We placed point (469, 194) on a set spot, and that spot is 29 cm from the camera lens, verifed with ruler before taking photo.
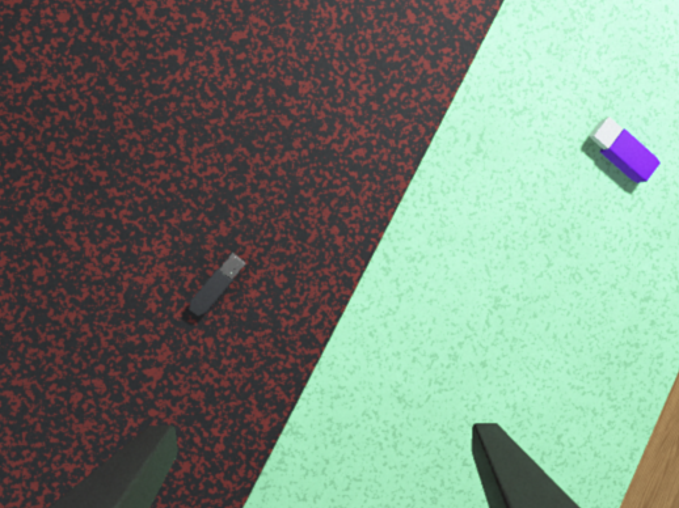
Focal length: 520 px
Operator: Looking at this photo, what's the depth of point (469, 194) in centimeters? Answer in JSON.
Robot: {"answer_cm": 29}
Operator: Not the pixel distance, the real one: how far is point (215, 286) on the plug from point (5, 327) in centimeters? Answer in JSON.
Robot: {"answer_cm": 10.8}
